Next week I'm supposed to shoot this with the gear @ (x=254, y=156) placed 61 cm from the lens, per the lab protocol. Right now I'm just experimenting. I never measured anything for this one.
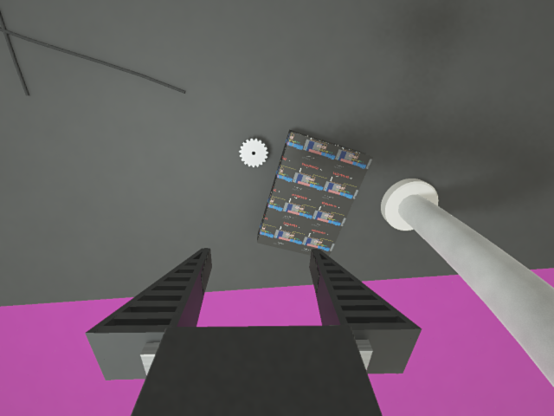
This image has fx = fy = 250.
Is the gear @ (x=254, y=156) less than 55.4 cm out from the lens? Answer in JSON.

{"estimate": true}

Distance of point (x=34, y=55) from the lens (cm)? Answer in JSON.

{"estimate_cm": 33.2}

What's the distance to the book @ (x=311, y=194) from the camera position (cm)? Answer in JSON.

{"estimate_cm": 39.5}

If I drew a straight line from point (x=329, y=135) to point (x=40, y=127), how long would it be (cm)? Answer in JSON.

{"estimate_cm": 42.9}

